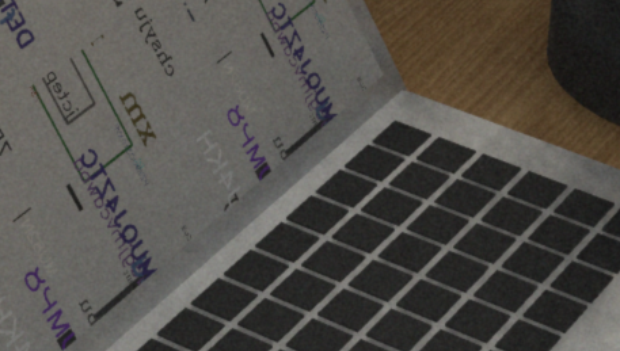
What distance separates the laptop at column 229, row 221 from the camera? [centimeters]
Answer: 78.6 centimeters
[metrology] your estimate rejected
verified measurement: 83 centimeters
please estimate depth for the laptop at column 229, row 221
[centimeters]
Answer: 83 centimeters
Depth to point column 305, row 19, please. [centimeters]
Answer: 87.5 centimeters
